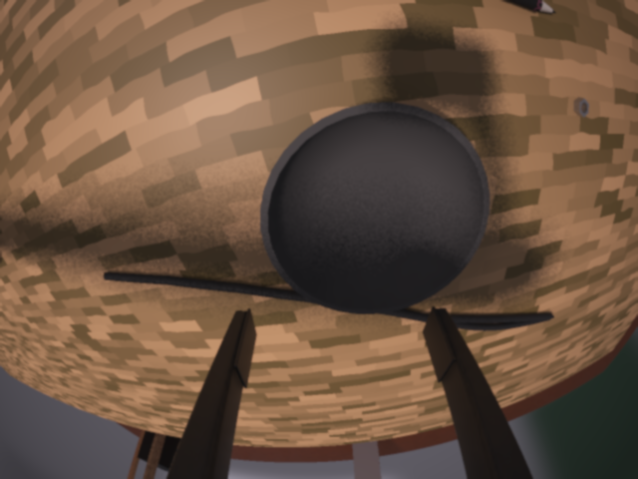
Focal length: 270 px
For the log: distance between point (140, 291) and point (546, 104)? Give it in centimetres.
27 cm.
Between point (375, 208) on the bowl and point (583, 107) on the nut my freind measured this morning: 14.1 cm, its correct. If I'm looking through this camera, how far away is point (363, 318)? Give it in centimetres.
16.7 cm.
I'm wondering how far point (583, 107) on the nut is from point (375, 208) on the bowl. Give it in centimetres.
14.1 cm.
